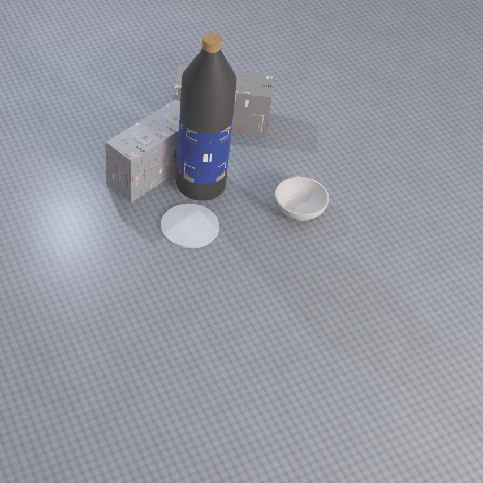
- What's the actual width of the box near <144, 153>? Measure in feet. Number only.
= 0.5
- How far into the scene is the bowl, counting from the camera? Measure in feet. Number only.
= 5.5
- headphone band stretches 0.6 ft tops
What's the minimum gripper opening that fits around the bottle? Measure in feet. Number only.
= 0.3
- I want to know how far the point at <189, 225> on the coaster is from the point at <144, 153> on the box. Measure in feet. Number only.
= 0.5
